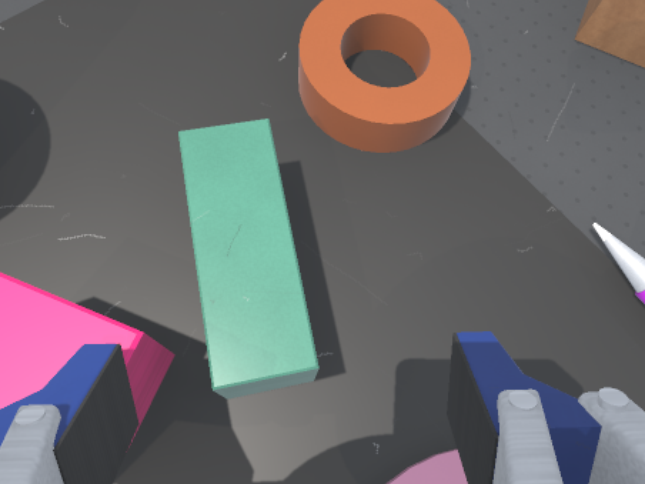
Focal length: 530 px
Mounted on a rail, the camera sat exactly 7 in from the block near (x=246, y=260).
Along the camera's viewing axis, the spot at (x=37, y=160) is 9 in out.
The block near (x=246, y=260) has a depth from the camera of 7 in.
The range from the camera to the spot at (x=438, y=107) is 9 in.
